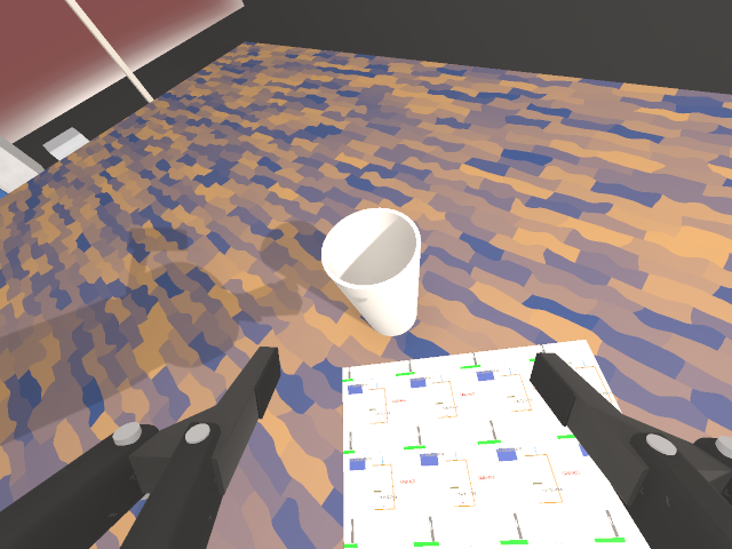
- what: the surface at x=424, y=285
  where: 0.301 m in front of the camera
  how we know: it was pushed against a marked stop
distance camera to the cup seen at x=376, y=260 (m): 0.261
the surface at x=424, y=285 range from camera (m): 0.301
